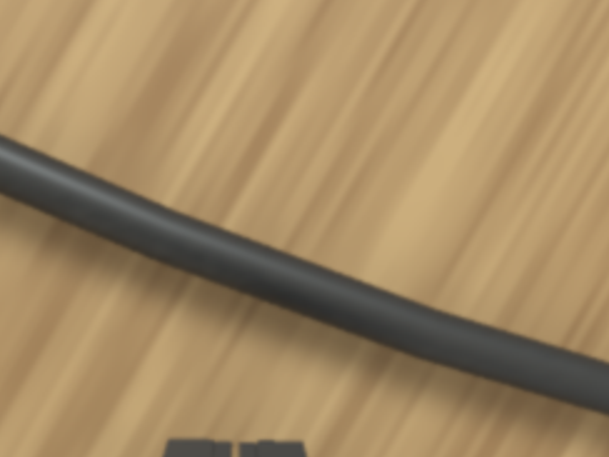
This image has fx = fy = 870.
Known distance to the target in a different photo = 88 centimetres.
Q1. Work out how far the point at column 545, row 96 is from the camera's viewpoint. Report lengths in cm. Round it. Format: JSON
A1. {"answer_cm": 12}

